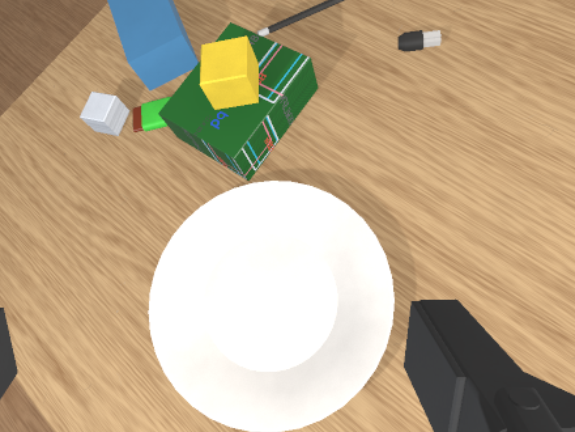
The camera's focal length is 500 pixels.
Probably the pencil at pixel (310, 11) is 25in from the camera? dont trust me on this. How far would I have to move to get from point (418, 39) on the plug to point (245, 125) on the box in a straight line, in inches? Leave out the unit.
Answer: 7
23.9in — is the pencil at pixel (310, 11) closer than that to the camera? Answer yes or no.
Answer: yes
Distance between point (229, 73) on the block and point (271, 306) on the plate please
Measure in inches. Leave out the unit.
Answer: 7.6
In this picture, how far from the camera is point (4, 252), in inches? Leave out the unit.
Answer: 19.3
